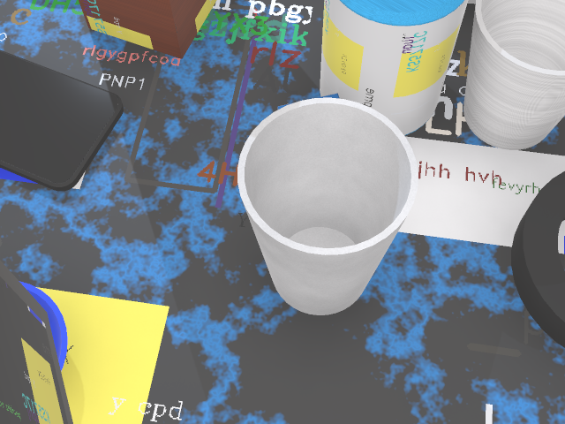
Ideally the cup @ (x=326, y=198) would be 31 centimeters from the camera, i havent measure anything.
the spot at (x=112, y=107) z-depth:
45.6 centimeters.
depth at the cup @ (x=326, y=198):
39.8 centimeters.
